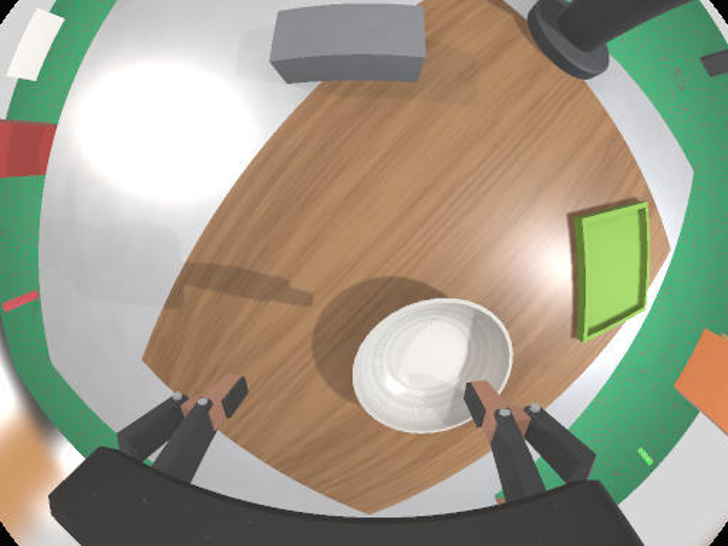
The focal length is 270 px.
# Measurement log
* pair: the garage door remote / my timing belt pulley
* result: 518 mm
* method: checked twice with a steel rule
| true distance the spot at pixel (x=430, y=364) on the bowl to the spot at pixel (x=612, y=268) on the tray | 205 mm. |
